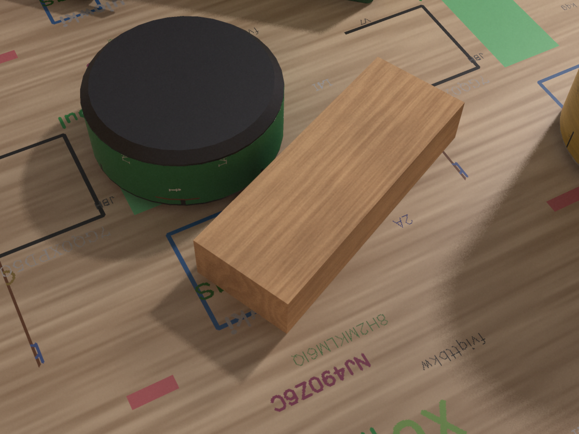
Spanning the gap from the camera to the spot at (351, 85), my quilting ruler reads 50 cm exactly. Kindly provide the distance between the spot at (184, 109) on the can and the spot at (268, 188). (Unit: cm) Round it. Approx. 7 cm
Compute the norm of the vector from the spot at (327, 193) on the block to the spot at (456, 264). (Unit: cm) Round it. Approx. 8 cm
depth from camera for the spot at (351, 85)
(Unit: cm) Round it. 50 cm
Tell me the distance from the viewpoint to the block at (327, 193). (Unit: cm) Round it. Approx. 45 cm
